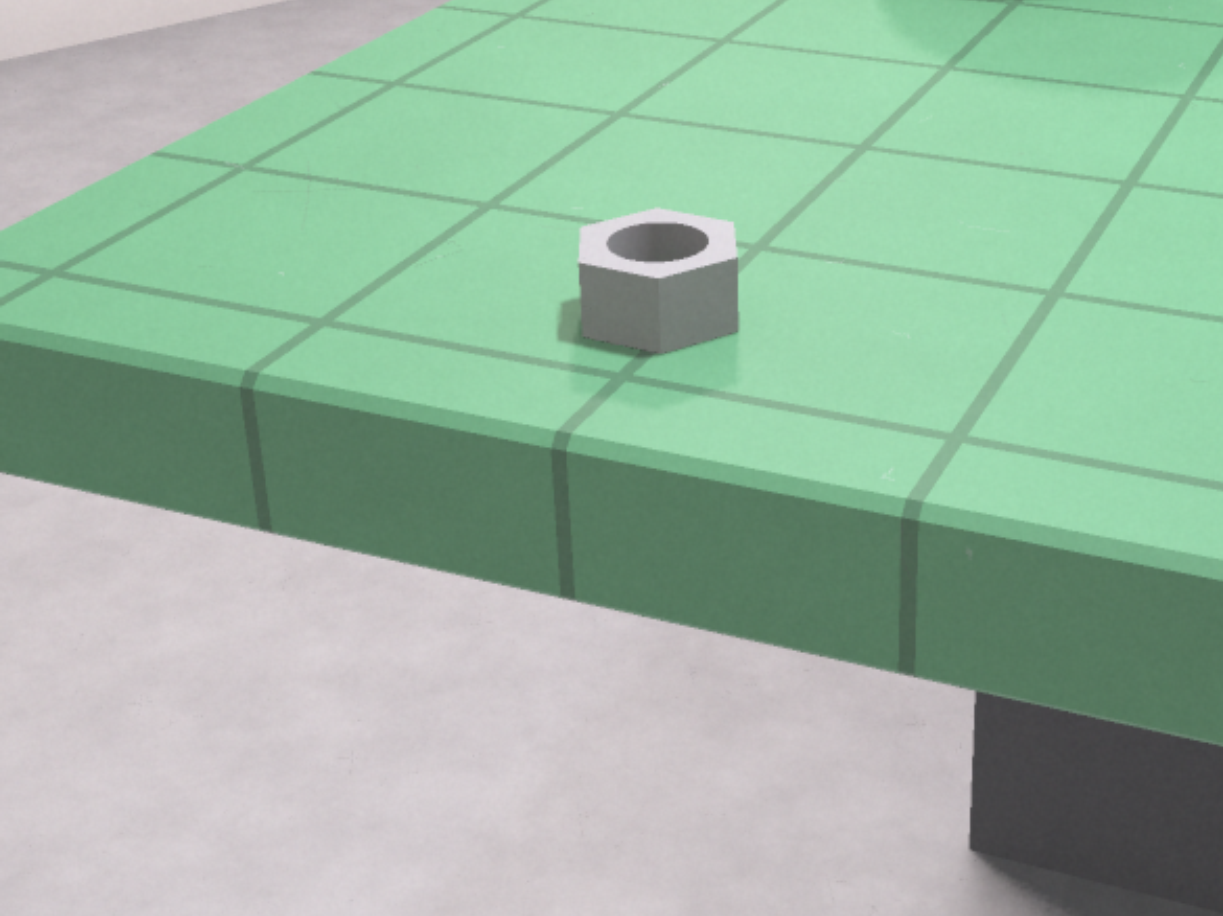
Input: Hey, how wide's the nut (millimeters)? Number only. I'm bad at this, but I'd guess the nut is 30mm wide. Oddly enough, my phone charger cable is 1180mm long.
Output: 25
